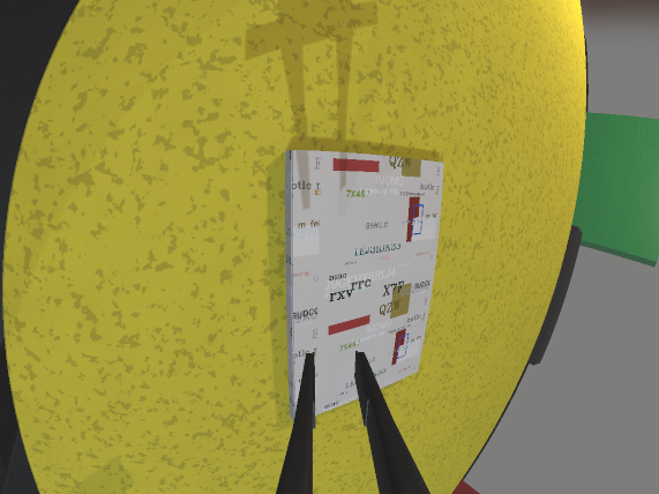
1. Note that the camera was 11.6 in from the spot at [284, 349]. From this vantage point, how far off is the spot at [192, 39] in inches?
7.4
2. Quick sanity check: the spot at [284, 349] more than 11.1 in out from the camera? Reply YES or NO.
YES.
